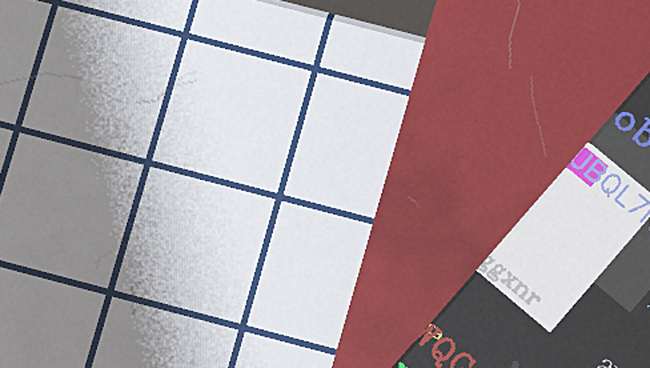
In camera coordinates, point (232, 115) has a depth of 59.1 cm.
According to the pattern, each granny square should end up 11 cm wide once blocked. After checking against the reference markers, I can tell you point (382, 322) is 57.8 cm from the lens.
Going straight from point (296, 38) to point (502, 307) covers 13.4 cm.
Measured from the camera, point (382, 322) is 57.8 cm away.
